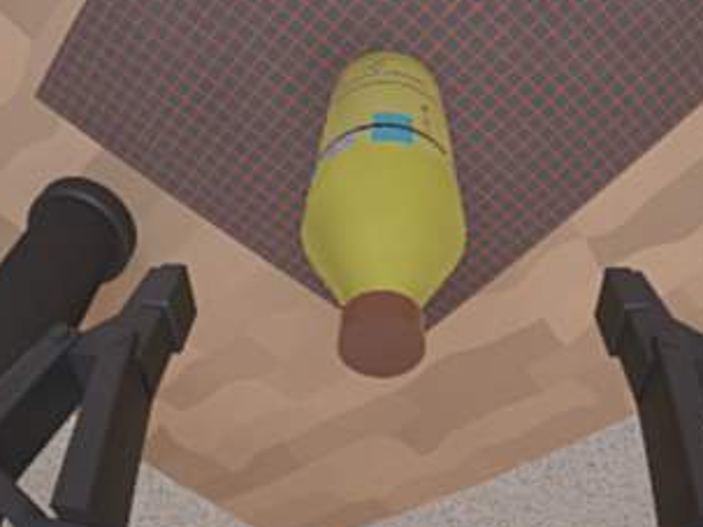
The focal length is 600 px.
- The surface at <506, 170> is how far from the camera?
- ~395 millimetres
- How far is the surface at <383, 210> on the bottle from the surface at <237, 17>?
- ~195 millimetres
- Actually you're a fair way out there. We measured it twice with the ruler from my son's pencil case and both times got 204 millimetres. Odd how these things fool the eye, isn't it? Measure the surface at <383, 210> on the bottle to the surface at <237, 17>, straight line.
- 204 millimetres
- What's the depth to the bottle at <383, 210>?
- ~233 millimetres
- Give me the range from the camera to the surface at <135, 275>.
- ~495 millimetres
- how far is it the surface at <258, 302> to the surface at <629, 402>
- ~387 millimetres
